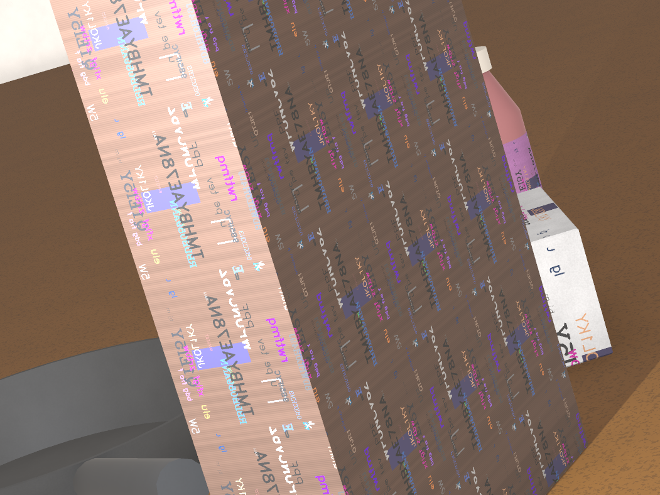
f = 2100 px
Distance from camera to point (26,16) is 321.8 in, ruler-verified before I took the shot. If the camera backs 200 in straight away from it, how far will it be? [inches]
Going by the figure you gave, it's 521.8 in.
